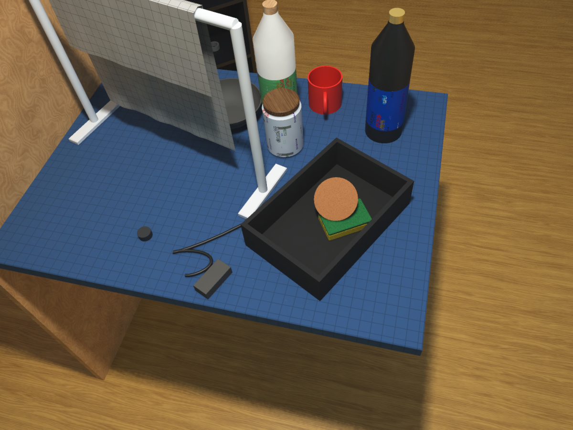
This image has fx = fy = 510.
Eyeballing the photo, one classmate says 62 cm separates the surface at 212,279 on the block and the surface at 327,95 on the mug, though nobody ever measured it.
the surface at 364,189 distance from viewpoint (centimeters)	111.7
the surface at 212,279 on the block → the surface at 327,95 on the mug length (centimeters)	53.1
